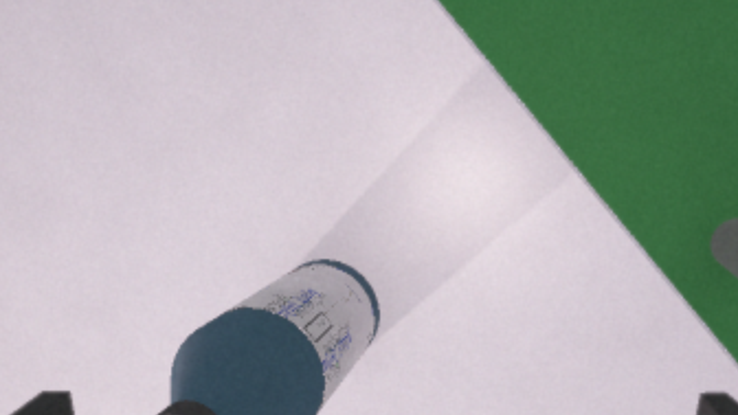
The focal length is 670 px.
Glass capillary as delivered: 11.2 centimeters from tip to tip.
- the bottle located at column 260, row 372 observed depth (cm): 28.4
